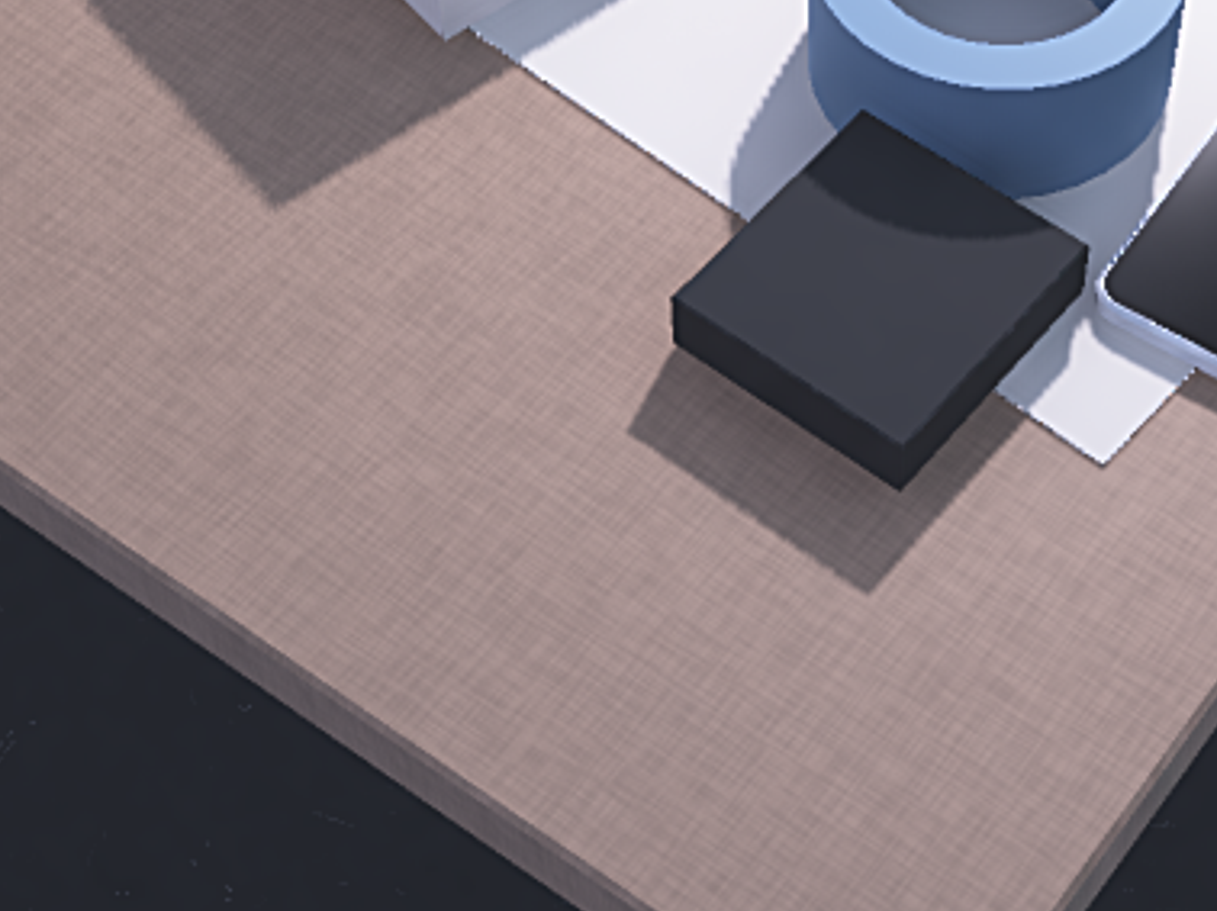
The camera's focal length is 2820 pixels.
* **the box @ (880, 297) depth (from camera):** 748mm
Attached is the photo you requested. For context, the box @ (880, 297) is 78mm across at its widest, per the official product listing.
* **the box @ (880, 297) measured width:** 78mm
